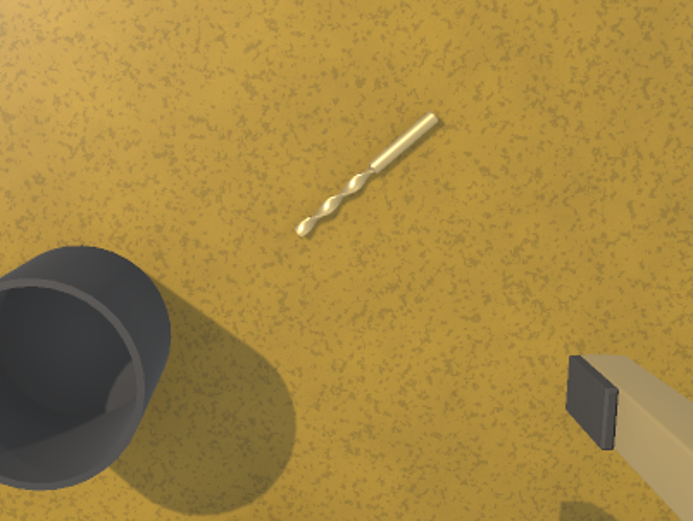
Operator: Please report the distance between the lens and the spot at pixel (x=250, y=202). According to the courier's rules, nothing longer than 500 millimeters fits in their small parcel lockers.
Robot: 385 millimeters
